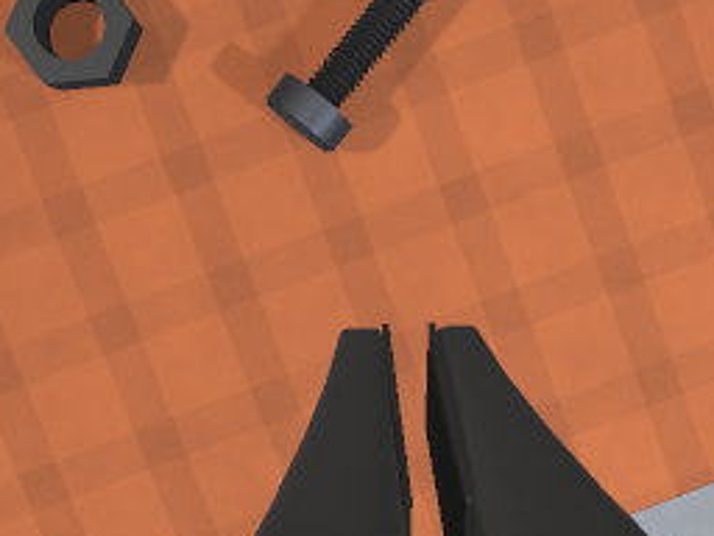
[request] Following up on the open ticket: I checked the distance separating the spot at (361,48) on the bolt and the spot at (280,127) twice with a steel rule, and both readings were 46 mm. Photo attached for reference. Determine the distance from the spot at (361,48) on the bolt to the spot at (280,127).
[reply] 46 mm
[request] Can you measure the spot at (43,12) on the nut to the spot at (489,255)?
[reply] 194 mm
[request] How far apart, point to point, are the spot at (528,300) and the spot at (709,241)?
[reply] 77 mm
